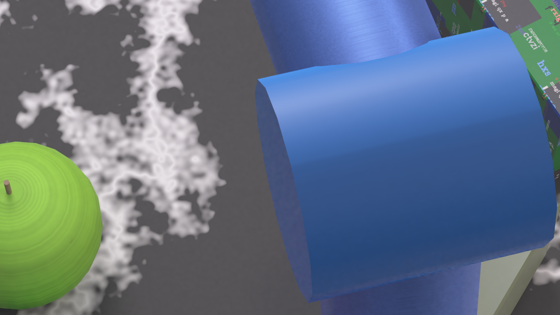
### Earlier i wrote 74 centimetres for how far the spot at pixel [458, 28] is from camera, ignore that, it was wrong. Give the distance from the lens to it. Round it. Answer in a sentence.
I'd estimate 96 centimetres.

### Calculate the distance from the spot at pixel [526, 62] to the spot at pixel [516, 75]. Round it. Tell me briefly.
Around 42 centimetres, point to point.

